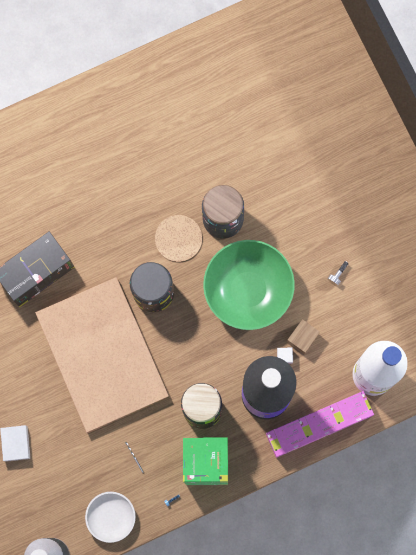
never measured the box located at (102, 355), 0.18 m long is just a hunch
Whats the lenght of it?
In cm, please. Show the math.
Distance from the camera ≈ 262.1 cm
Edge pixels: (75, 294), (128, 415)
Apparent size = √((128 − 75)² + (415 − 294)²) = 132 px
Focal length ≈ 1460 px
True size = distance from the camera × apparent size / focal length = 262.1 × 132 / 1460 = 23.7 cm
